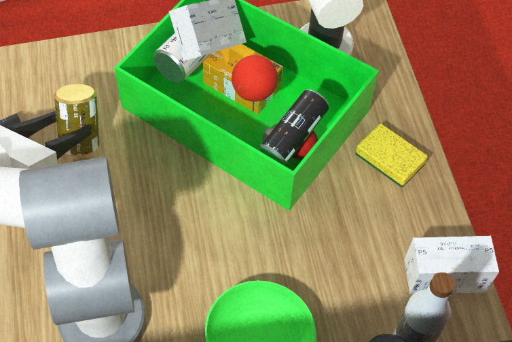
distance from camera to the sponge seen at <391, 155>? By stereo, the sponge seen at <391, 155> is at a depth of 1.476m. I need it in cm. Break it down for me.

Depth = 147.6 cm, as given
No estimate is needed, so the answer is 147.6 cm.
